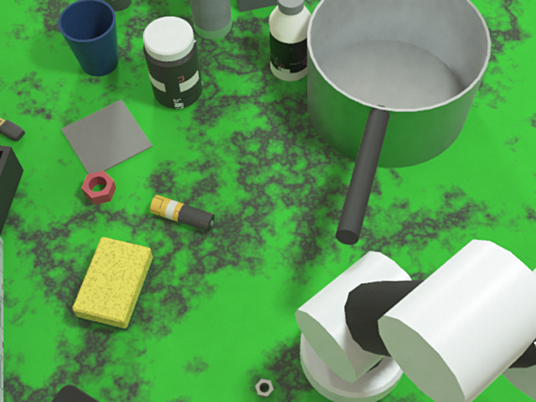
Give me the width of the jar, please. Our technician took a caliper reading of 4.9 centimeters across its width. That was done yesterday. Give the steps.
Actual span ≈ 4.9 cm (from the question)
Answer: 4.9 cm
